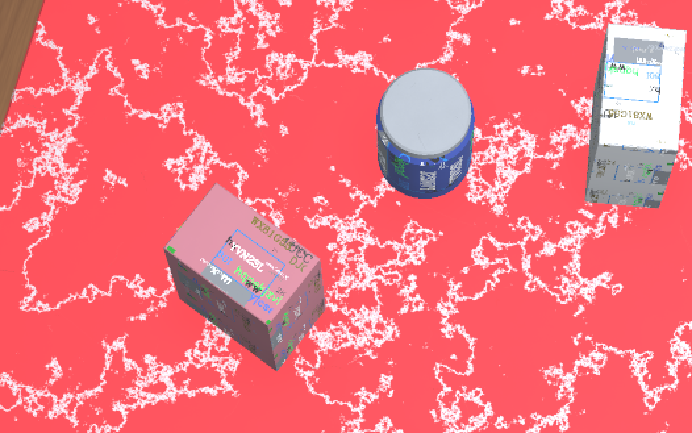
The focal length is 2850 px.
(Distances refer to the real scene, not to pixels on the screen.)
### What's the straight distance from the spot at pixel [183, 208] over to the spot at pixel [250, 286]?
0.21 metres

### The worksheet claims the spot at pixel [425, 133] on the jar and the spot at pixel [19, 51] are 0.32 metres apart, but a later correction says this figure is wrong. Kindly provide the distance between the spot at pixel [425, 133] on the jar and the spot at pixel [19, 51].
1.23 metres

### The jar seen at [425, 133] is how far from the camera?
2.22 metres

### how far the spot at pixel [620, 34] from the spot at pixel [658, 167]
0.11 metres

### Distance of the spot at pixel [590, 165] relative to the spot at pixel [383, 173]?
0.17 metres

